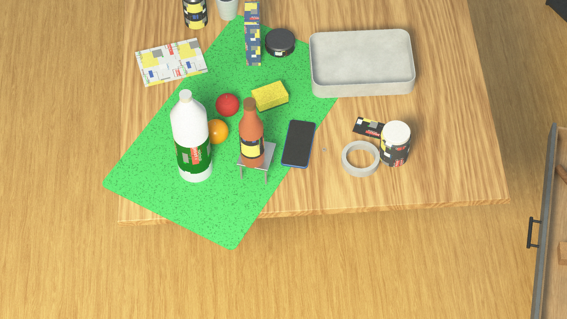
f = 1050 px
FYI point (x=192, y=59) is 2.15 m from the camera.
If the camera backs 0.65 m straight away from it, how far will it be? 2.8 m
